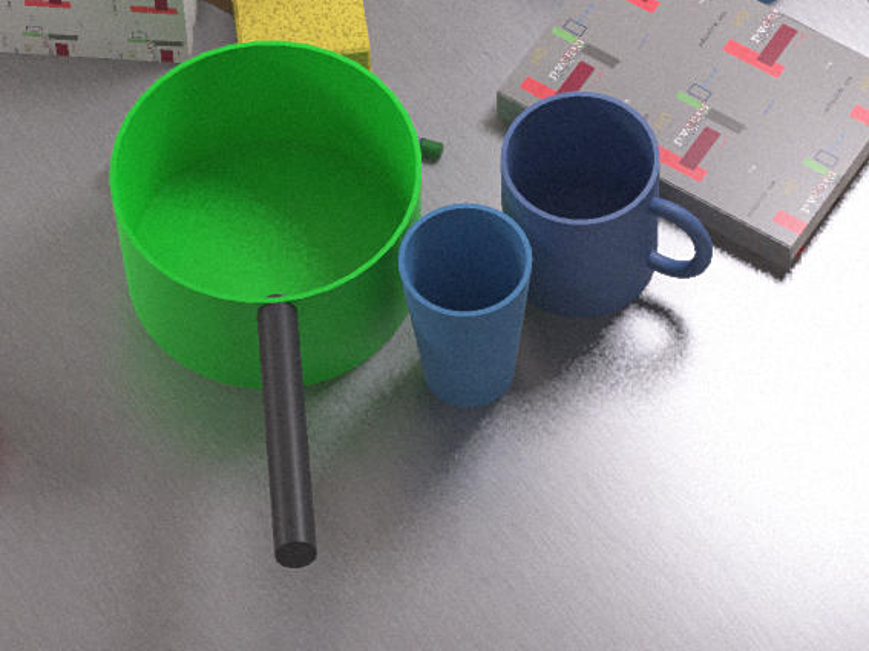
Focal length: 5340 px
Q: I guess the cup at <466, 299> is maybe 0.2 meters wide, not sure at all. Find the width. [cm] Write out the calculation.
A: Depth ≈ 283.0 cm
Endpoints: (408, 305), (524, 305)
Span in pixels = 524 - 408 = 116 px
True span = depth * span in pixels / focal length = 283.0 * 116 / 5340 = 6.1 cm
